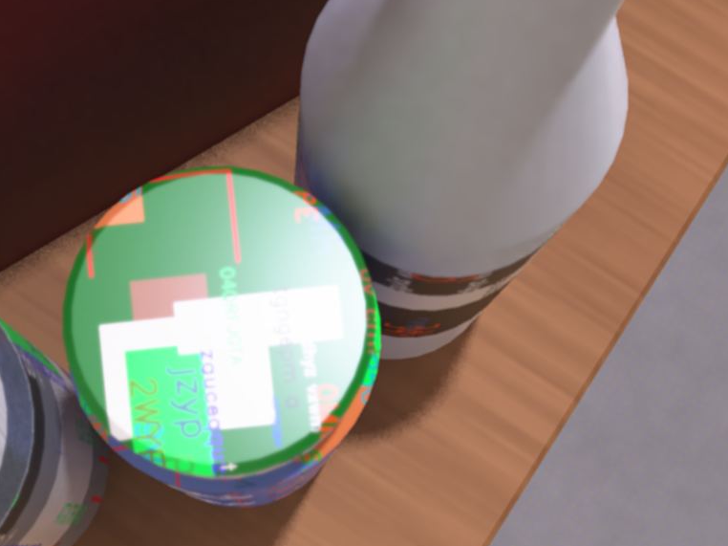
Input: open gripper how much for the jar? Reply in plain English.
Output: Maybe 6 centimeters.
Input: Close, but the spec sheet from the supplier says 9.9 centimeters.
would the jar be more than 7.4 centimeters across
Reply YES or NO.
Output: YES
